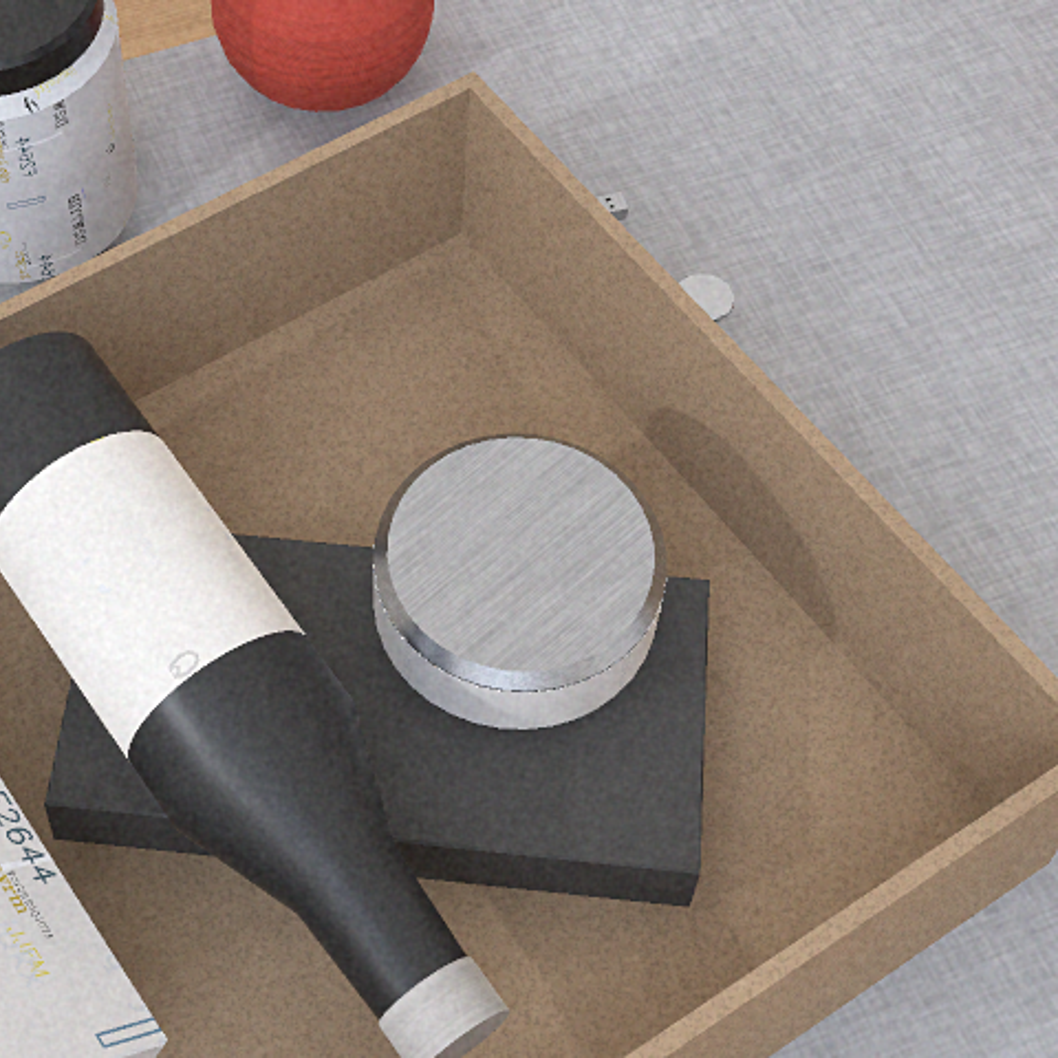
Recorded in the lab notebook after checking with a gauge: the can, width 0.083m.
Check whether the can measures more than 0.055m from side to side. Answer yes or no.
Yes
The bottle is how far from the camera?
0.577m
